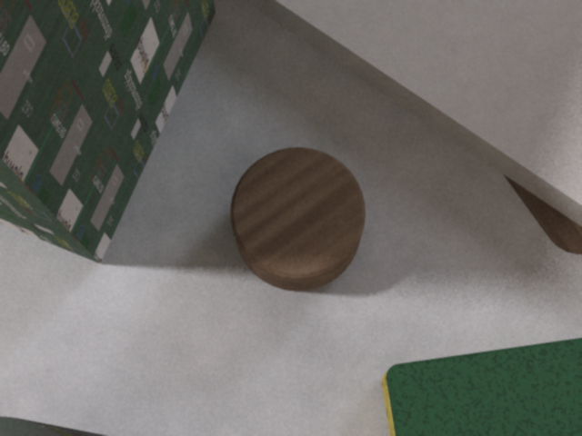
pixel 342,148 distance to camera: 345 mm
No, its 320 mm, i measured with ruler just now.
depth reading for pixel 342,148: 320 mm
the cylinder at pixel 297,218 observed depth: 291 mm
